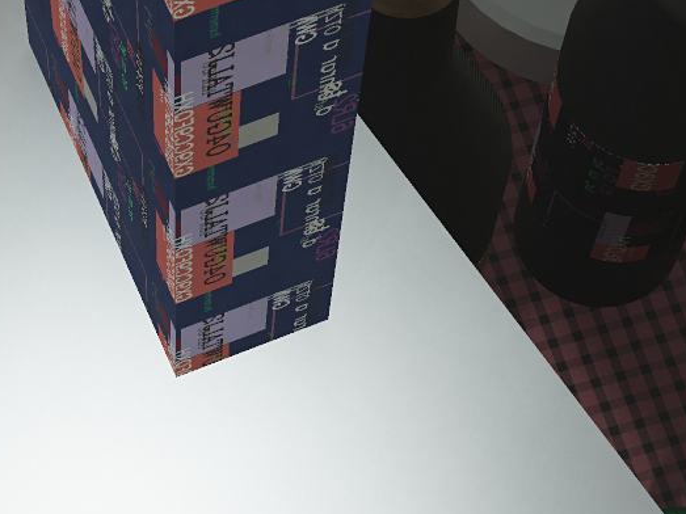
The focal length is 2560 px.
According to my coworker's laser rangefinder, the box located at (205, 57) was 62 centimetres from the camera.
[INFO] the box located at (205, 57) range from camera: 62 centimetres
